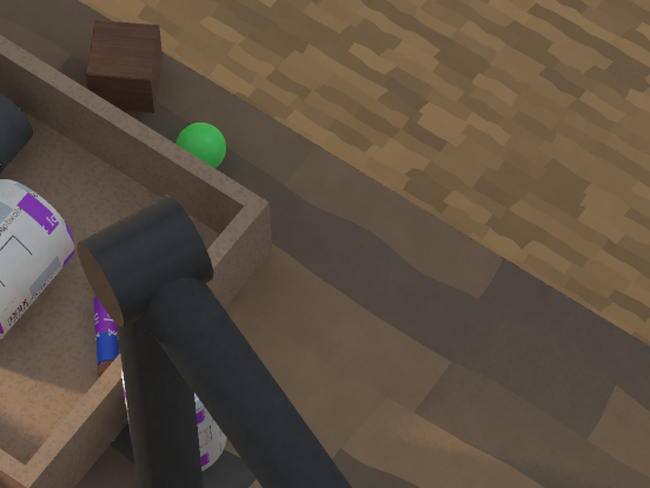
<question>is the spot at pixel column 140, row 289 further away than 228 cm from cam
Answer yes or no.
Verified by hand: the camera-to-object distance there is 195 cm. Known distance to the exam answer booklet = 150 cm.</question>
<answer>No</answer>
